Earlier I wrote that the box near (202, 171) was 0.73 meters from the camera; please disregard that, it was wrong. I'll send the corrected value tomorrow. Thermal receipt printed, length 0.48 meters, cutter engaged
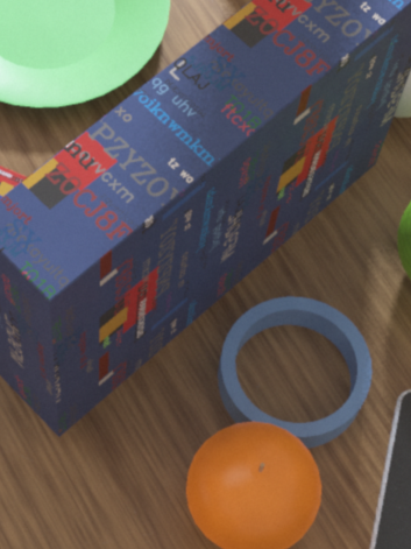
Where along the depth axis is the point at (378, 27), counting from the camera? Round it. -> About 0.75 meters from the camera.
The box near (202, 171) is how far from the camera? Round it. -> Estimated at 0.7 meters.
